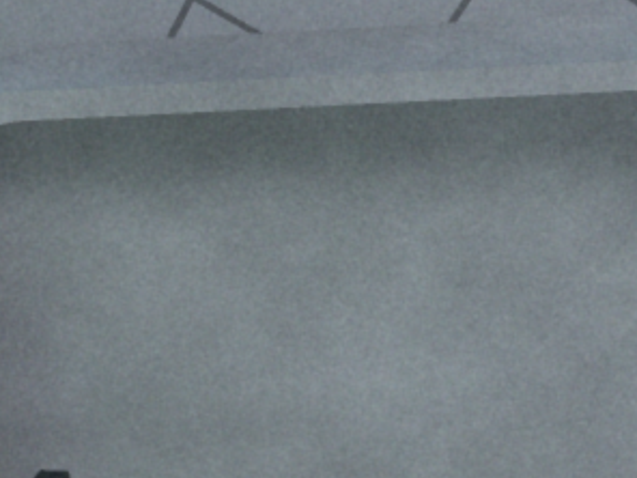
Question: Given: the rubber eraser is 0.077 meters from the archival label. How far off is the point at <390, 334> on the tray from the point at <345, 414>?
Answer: 0.031 meters

